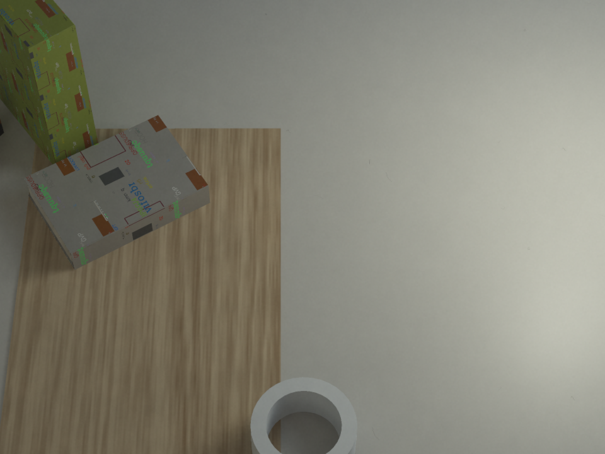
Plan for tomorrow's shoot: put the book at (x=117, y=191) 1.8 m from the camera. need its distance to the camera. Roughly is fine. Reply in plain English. Measured from the camera, the book at (x=117, y=191) is 1.5 m away.
